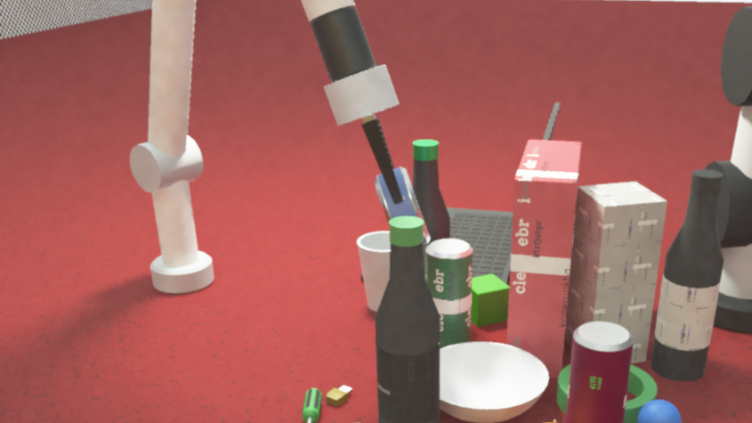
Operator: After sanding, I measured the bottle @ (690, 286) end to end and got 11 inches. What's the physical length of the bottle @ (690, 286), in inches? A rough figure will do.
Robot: 11 inches
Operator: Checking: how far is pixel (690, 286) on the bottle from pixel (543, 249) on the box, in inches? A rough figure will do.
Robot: 8 inches
